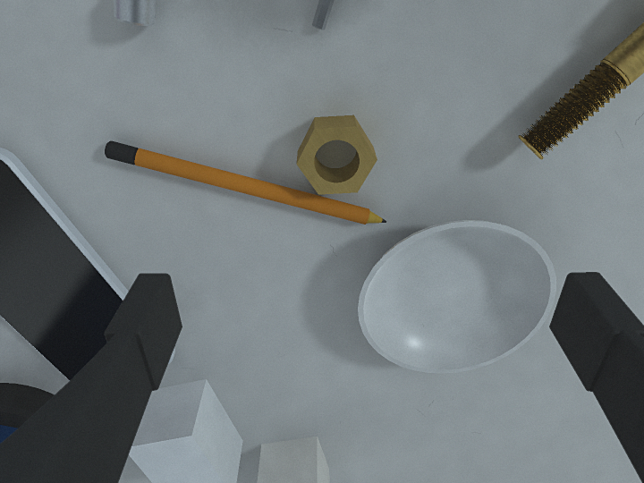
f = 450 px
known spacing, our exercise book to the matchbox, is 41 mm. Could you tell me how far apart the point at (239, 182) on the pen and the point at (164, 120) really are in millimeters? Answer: 45
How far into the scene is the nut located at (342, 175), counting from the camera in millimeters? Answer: 218
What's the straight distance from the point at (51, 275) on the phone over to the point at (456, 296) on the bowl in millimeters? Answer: 229
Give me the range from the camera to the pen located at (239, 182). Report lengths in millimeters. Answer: 222
